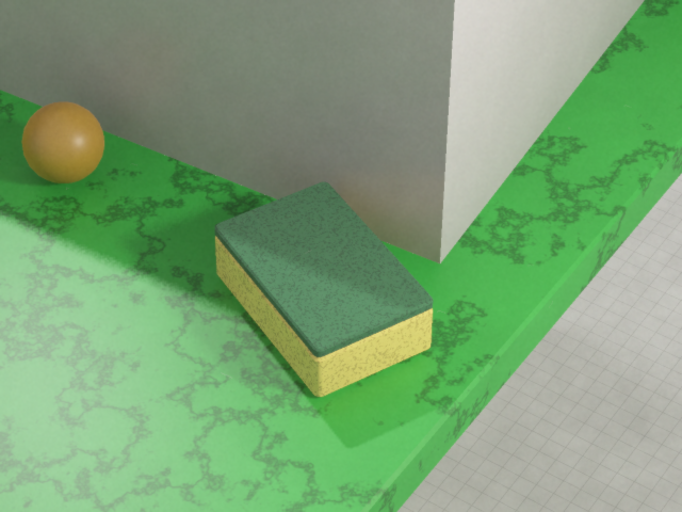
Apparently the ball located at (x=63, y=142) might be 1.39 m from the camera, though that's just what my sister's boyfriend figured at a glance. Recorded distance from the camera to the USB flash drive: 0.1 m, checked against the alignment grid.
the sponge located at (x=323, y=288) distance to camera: 0.918 m
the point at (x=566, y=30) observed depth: 1.028 m
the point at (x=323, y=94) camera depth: 0.947 m
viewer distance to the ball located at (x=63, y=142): 0.992 m
